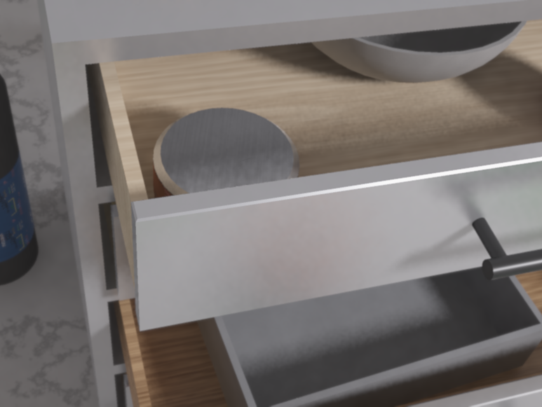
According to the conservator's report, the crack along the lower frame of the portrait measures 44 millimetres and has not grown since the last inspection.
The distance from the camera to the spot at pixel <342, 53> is 504 millimetres.
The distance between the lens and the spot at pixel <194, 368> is 632 millimetres.
